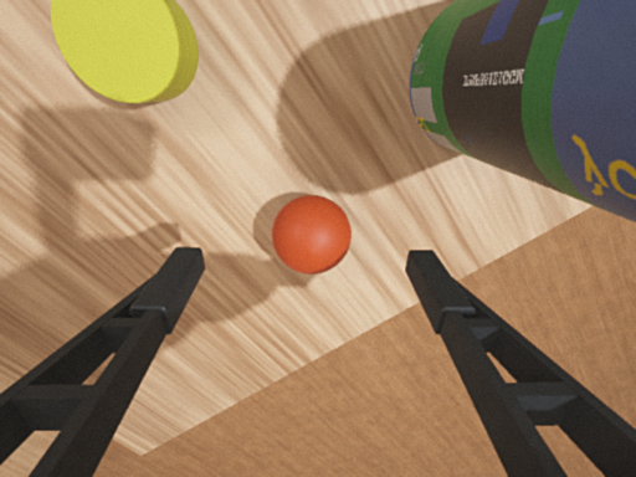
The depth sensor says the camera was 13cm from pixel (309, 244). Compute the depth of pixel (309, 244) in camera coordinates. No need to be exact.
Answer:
13cm.
